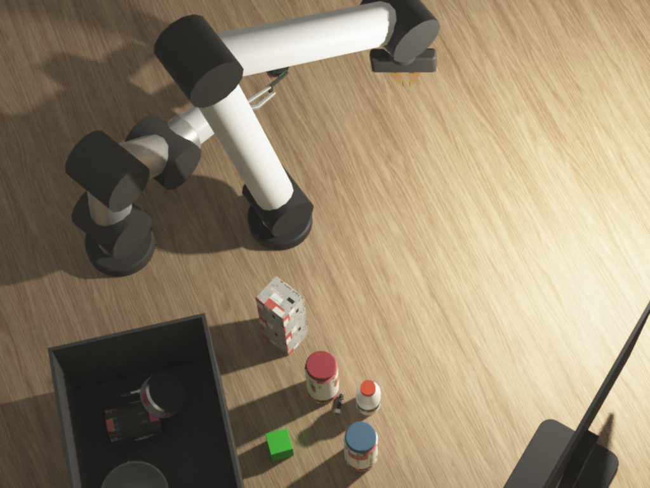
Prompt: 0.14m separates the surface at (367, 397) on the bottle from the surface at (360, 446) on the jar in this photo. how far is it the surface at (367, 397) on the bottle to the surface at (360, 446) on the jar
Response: 0.14m.

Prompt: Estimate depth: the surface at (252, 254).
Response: Roughly 3.42m.

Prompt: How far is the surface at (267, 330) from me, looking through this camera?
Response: Roughly 3.27m.

